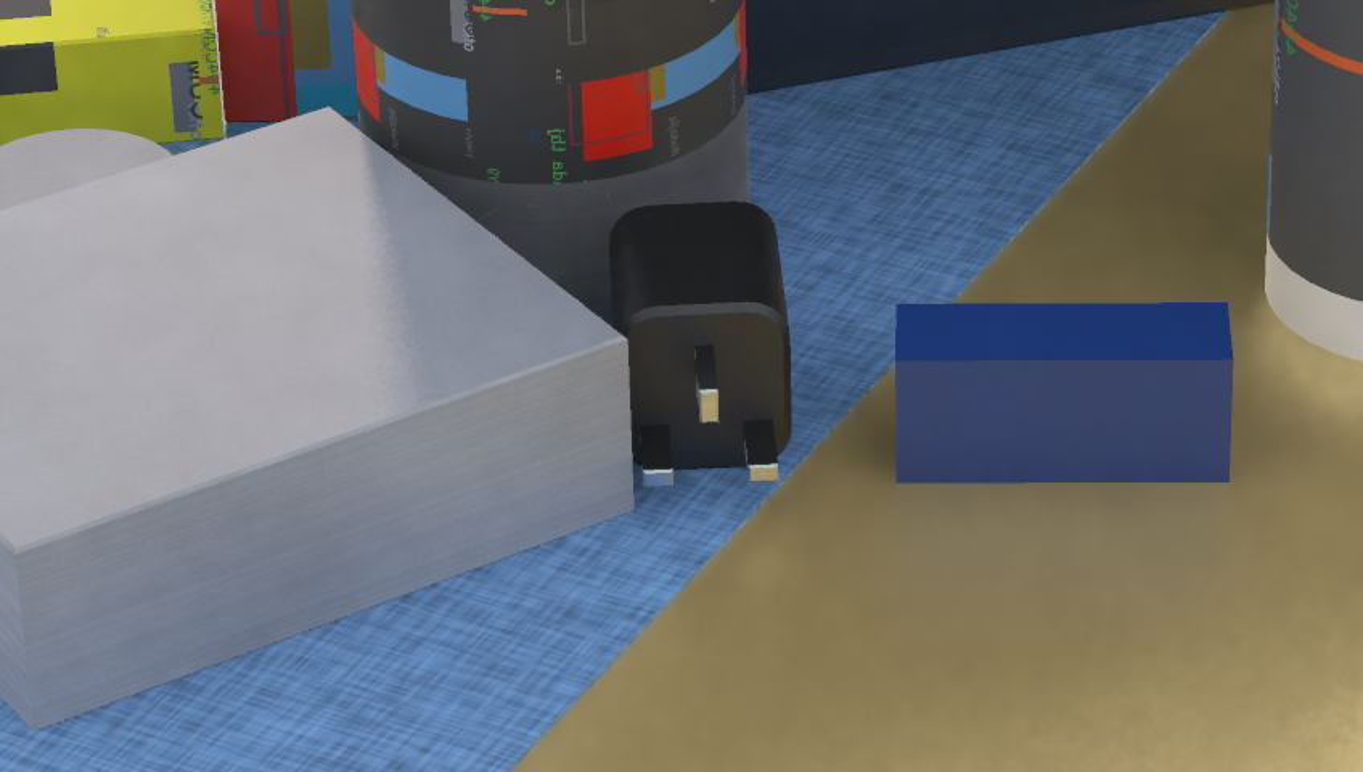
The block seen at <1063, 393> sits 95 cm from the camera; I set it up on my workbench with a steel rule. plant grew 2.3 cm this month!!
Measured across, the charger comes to 3 cm.
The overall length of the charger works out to 5 cm.
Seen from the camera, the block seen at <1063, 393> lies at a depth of 95 cm.
